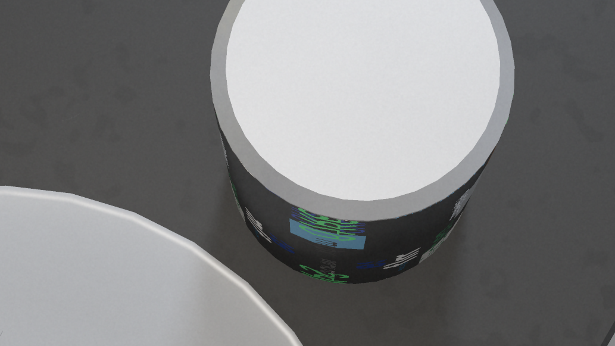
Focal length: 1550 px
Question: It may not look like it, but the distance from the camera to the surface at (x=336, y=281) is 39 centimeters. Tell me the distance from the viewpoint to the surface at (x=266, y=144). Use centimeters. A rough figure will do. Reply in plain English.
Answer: That's 31 centimeters.

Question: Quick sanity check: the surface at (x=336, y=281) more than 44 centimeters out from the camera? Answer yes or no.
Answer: No

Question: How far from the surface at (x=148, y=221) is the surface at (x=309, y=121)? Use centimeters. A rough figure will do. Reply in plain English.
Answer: It comes to 8 centimeters.

